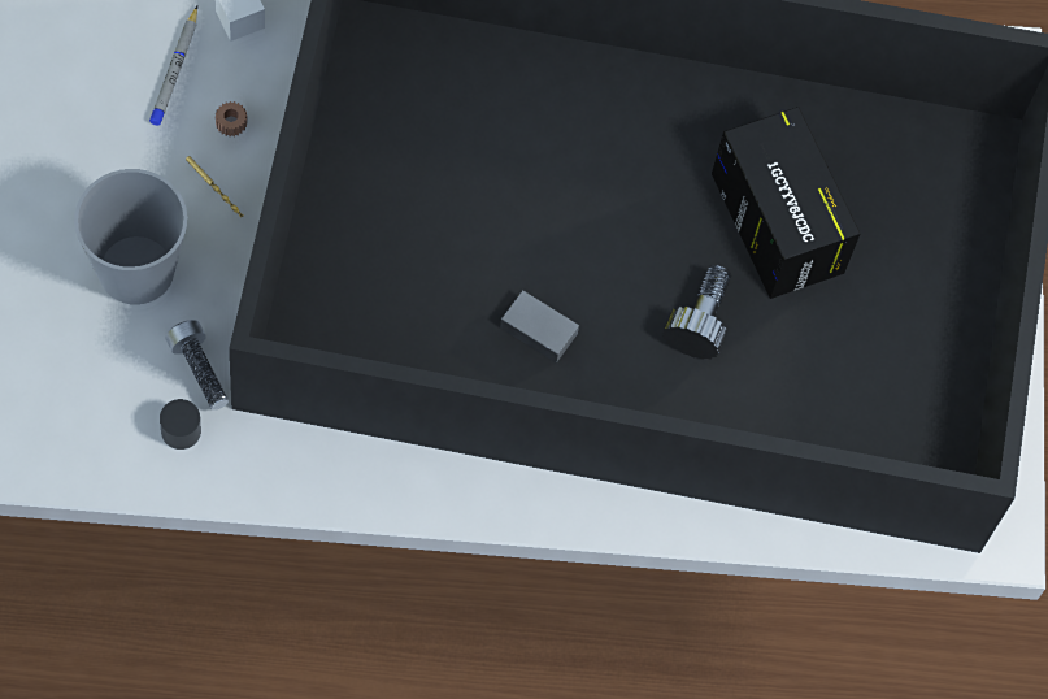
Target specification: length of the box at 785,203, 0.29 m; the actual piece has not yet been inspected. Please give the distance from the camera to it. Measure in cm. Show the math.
Physical size ≈ 13.8 cm
Opposite edges: (748, 124), (821, 279)
Size in the image = √((821 − 748)² + (279 − 124)²) = 171 px
Focal length ≈ 2990 px
Distance from the camera = focal length × physical size ÷ size in the image = 2990 × 13.8 ÷ 171 = 241.3 cm
